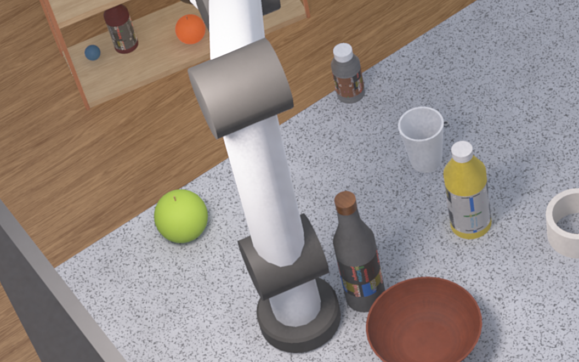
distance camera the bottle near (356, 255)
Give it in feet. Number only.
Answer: 7.4
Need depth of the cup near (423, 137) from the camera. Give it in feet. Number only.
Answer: 8.2
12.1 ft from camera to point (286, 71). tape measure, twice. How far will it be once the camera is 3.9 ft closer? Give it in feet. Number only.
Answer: 8.2
